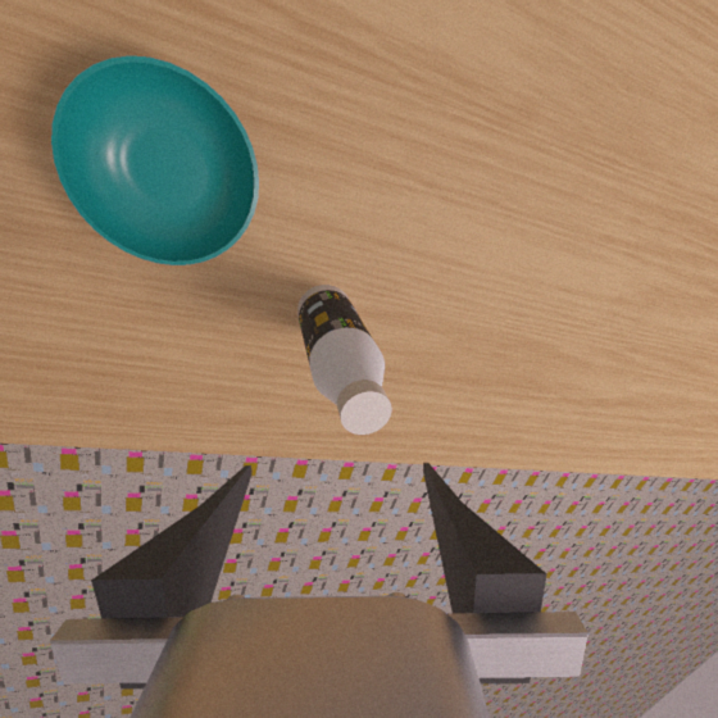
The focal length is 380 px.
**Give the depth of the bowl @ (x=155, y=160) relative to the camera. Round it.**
about 27 cm

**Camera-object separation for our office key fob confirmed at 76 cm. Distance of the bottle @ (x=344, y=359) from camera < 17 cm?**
no

